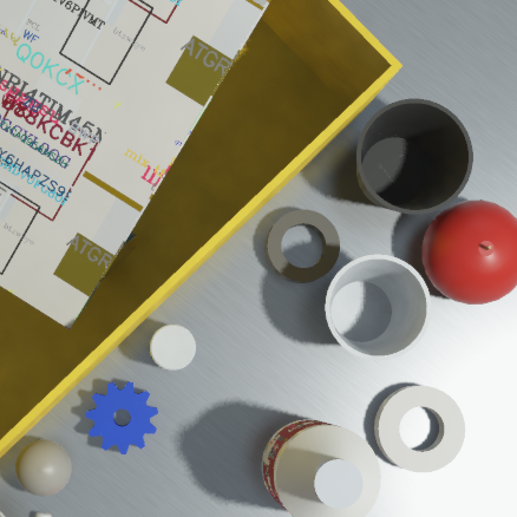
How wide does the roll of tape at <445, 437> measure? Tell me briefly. Approximately 64 millimeters.
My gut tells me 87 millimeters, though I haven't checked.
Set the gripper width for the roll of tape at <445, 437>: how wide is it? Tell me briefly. 64 millimeters, roughly.
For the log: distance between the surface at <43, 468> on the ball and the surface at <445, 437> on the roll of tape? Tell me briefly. That's roughly 285 millimeters.
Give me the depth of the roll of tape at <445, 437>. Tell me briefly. Its depth is about 1063 millimeters.
